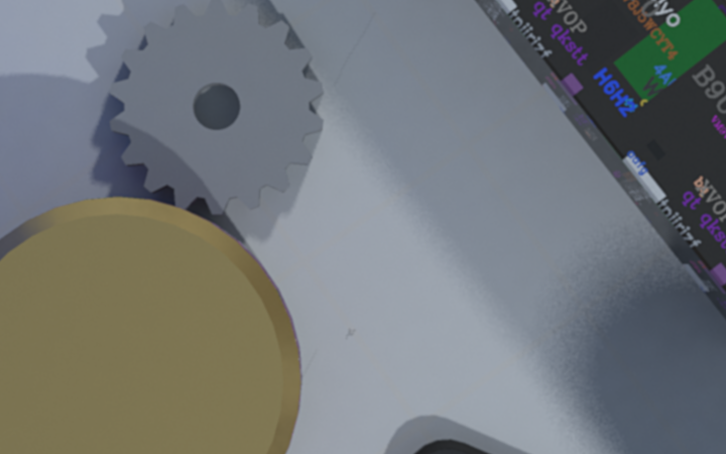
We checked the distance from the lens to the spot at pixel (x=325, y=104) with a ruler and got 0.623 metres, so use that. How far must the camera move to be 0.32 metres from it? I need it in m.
0.303
